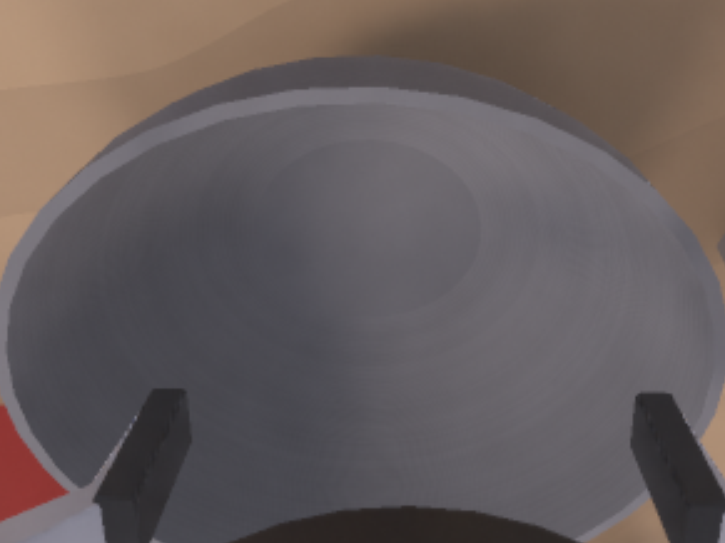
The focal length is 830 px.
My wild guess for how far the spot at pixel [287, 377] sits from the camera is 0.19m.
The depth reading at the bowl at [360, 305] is 0.24m.
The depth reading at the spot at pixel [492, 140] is 0.2m.
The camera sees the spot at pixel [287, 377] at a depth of 0.25m.
